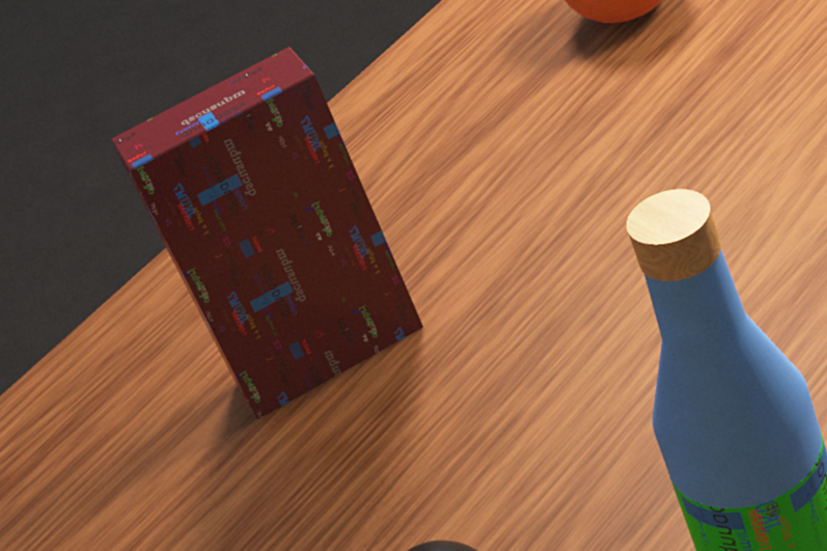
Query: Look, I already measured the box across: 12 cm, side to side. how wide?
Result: 12 cm wide.
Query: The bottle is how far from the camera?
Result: It's 81.3 cm away.
